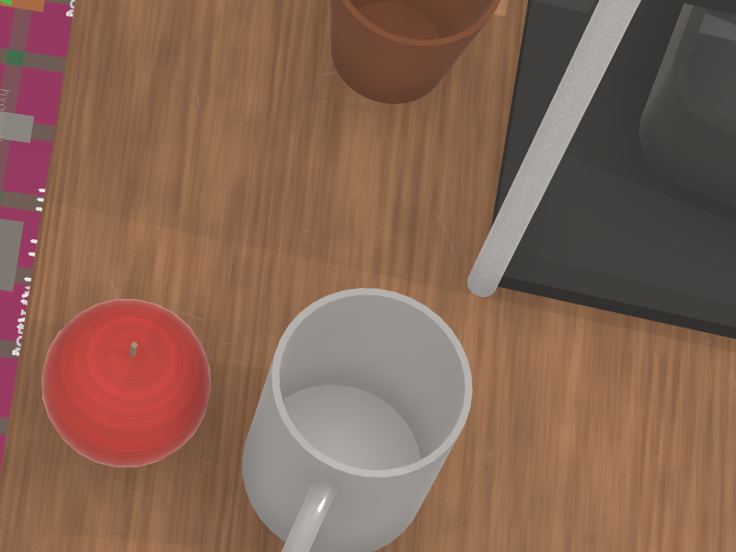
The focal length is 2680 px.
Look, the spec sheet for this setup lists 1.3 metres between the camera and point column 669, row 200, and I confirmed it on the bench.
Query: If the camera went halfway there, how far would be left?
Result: 0.65 metres.
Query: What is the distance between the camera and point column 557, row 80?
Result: 1.32 metres.
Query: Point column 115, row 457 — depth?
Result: 1.17 metres.
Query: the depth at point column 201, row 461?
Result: 1.22 metres.
